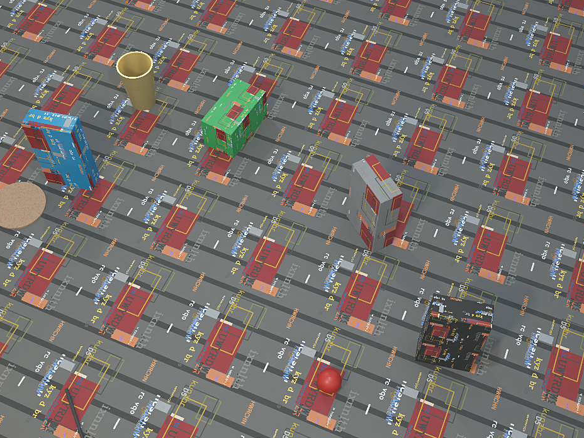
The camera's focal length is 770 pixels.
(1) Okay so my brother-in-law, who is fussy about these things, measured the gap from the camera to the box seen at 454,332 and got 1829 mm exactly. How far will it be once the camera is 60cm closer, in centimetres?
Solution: 122.9cm
